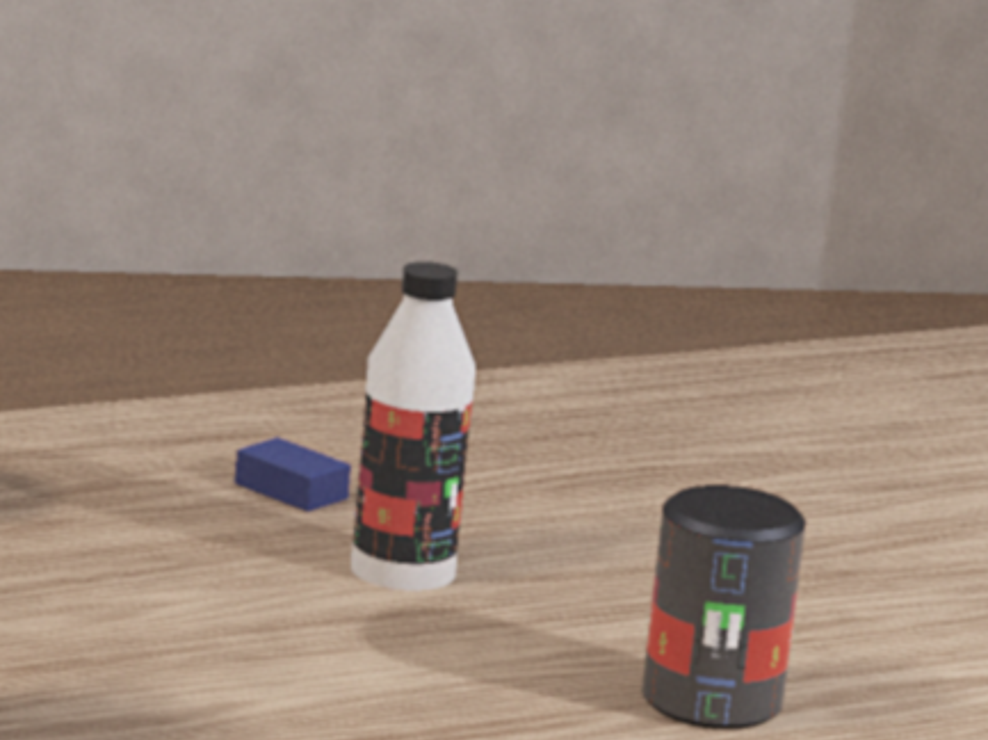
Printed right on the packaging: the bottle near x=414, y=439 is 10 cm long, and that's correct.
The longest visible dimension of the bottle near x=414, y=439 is 10 cm.
